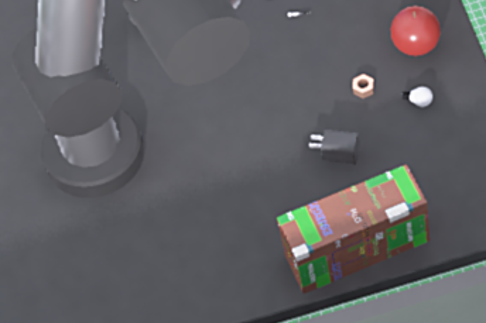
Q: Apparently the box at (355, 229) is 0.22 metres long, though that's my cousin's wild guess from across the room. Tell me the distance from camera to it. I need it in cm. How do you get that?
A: Physical size: about 17.8 cm
Endpoints: (287, 257), (424, 199)
Size in pixels = sqrt((424 - 287)^2 + (257 - 199)^2) = 149 px
Focal length: about 1660 px
Distance = focal length * physical size / size in pixels = 1660 * 17.8 / 149 = 198.3 cm
